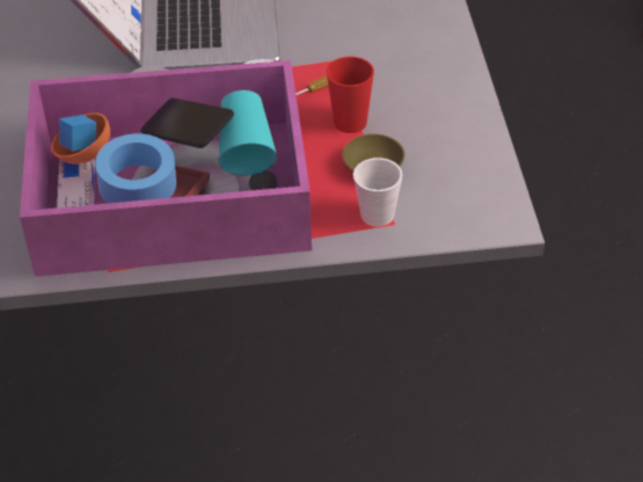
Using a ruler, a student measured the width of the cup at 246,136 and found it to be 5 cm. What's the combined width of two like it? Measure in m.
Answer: 0.1 metres
